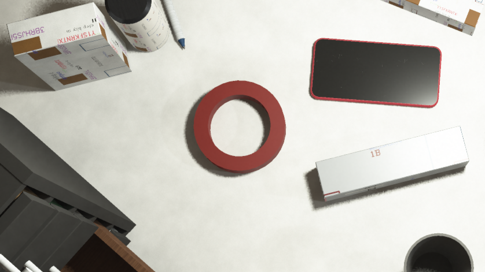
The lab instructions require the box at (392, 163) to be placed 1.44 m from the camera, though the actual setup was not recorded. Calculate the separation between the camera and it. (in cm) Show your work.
Real size ≈ 4.8 cm
Endpoints: (387, 144), (397, 182)
Apparent size = √((397 - 387)² + (182 - 144)²) = 39 px
Focal length ≈ 1120 px
Distance from the camera = focal length · real size / apparent size = 1120 · 4.8 / 39 = 137.8 cm
